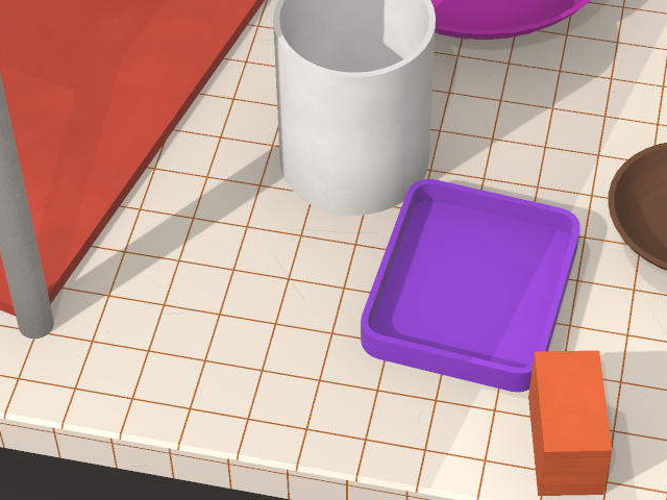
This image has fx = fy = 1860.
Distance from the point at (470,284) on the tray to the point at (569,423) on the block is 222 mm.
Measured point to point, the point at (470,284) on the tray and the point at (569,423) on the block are 222 mm apart.
